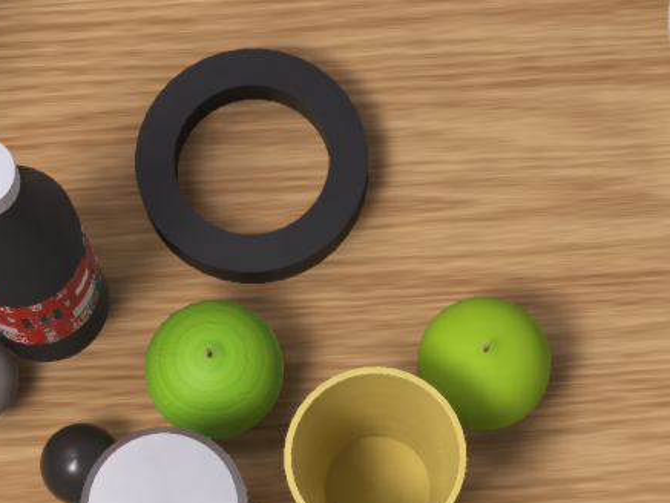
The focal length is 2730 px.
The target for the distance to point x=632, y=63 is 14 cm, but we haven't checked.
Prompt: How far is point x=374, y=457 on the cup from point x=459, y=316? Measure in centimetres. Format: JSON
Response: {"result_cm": 9}

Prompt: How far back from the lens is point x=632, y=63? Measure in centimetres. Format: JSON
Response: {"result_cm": 137}

